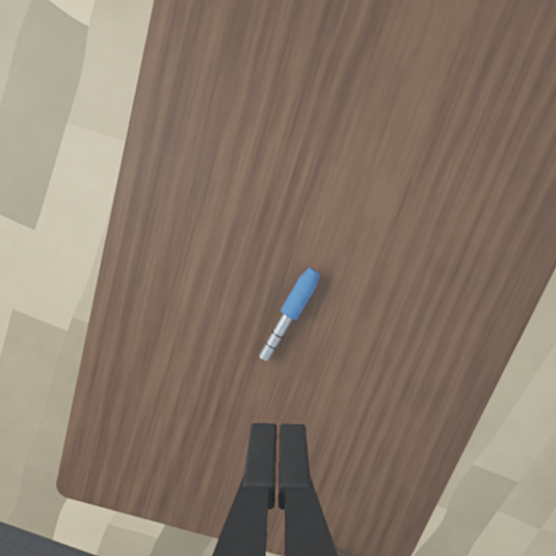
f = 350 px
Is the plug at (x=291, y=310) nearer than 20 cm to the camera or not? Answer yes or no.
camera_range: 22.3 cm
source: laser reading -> no
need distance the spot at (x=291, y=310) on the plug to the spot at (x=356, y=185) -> 8.9 cm
